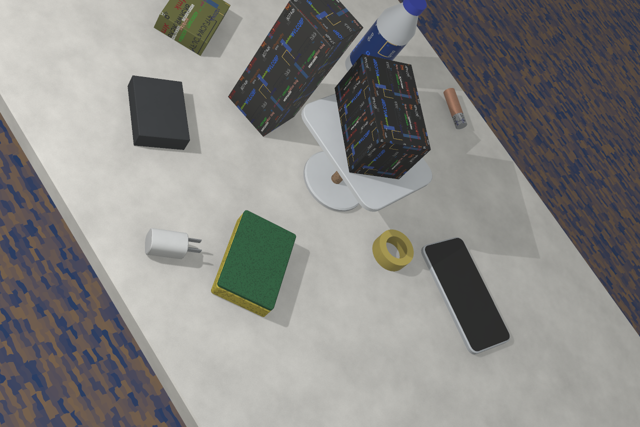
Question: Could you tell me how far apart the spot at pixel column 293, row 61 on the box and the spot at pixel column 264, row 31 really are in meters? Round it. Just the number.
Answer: 0.22

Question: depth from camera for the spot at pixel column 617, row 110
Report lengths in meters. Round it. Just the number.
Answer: 2.78

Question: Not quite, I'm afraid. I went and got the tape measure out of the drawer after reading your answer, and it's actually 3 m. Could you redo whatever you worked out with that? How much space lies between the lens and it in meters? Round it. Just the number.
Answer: 3

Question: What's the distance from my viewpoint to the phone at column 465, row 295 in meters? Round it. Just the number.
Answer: 1.18

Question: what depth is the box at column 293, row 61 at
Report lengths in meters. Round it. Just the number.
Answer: 1.04

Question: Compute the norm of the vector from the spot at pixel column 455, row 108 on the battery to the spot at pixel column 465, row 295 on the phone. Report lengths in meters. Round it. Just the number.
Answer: 0.34

